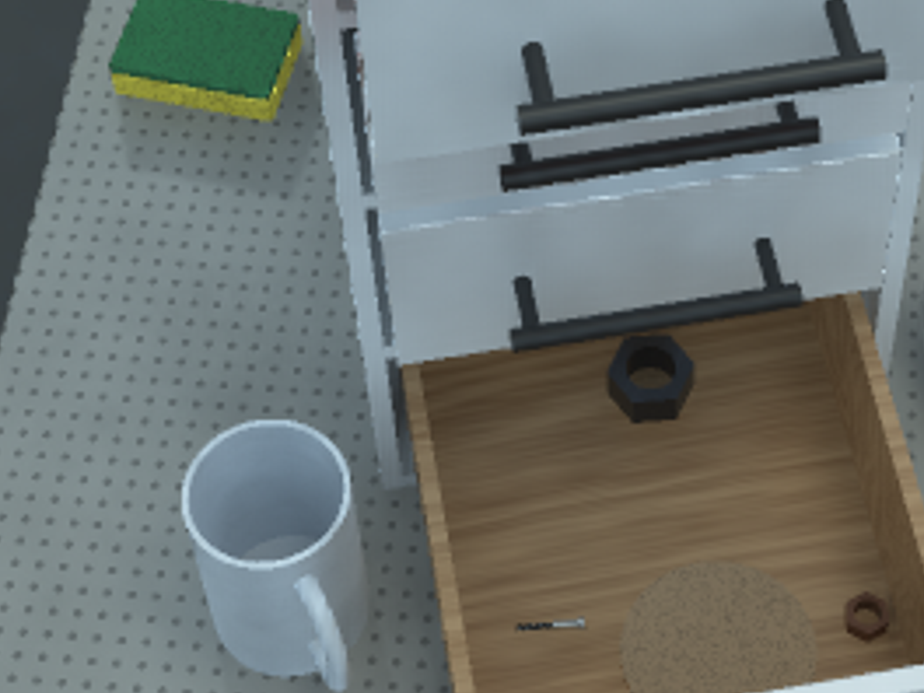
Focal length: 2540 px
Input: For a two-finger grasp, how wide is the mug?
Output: It measures about 0.07 meters.
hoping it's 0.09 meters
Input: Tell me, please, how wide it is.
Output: That'd be about 0.07 meters.
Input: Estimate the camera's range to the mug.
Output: Somewhere near 1.23 meters.
